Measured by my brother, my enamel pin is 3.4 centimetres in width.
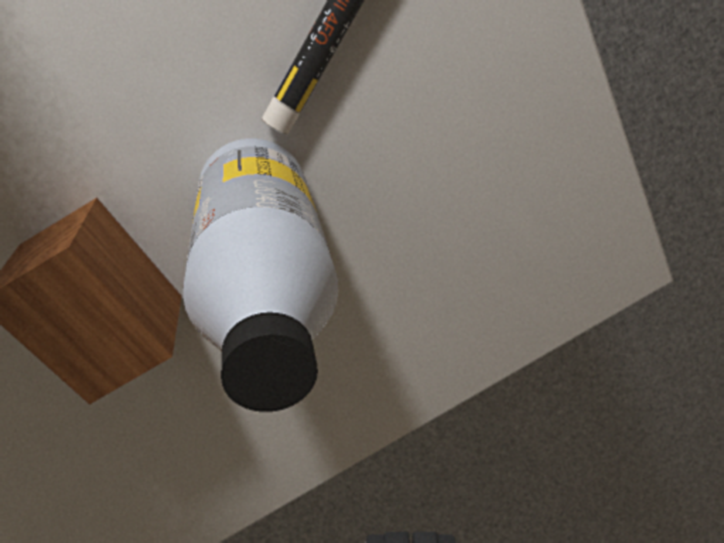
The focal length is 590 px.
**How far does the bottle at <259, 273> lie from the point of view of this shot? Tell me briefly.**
20.1 centimetres, roughly.

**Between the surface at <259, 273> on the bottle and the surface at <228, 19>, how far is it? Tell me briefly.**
They're about 15.2 centimetres apart.

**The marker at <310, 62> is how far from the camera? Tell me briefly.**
Roughly 28.8 centimetres from the viewpoint.

